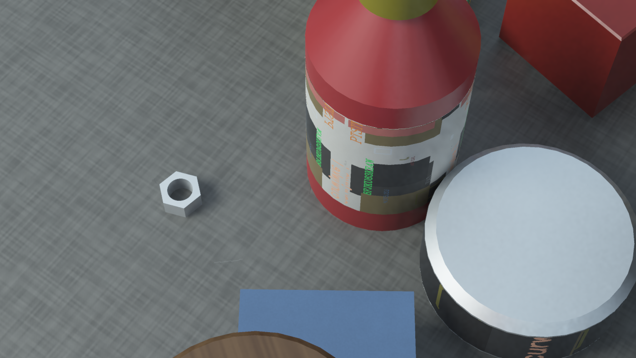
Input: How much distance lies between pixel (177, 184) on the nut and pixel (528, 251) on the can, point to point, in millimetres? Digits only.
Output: 152
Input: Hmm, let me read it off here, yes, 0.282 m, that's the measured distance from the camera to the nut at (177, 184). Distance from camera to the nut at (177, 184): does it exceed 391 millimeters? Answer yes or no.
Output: No.
